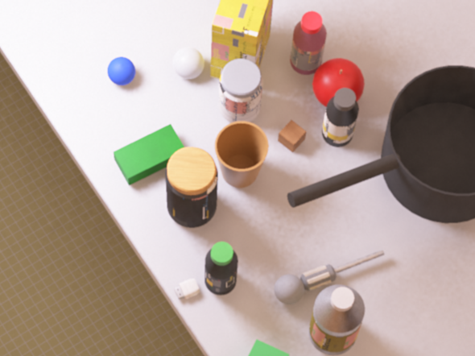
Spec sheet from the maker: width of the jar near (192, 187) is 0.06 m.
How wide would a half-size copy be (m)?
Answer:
0.03 m
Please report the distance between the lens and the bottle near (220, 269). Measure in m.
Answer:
1.88 m
